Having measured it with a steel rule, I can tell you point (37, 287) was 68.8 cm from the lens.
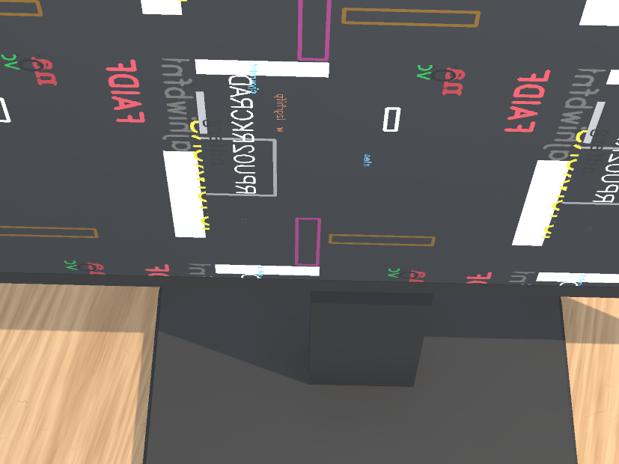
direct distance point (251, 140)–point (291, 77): 3.9 cm
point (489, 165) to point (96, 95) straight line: 14.3 cm
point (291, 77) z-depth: 41.3 cm
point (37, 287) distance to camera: 68.8 cm
